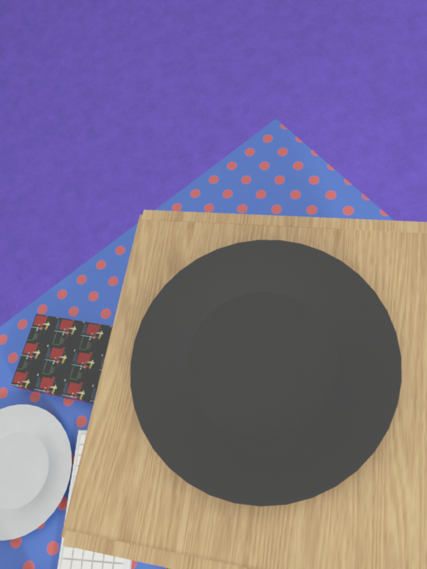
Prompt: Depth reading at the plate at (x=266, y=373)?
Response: ~501mm

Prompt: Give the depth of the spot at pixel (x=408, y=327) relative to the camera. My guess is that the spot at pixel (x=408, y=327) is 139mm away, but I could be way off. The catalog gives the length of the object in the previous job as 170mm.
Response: ~496mm

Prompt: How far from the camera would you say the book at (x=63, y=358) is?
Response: ~1041mm

